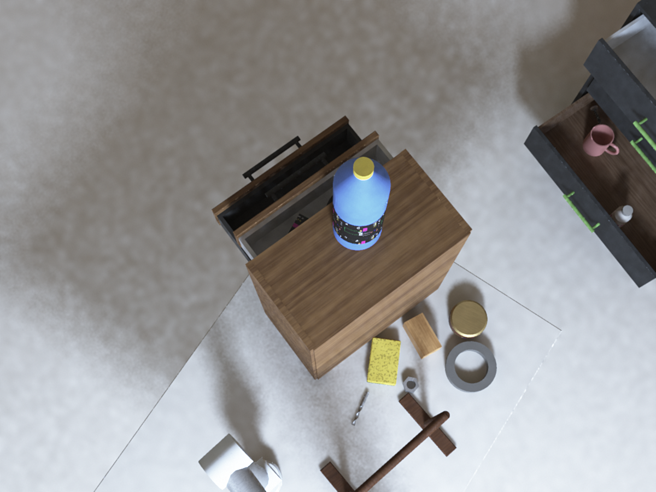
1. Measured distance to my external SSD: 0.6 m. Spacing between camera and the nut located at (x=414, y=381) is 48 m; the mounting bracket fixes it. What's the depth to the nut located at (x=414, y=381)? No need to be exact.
About 1.9 m, going by the photo. Is 48 m a typo?
